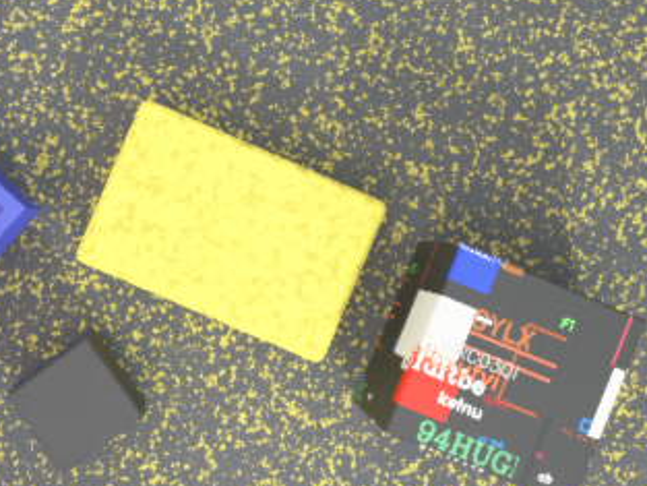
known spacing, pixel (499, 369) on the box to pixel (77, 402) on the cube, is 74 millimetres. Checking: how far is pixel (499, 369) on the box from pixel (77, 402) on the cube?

74 millimetres.

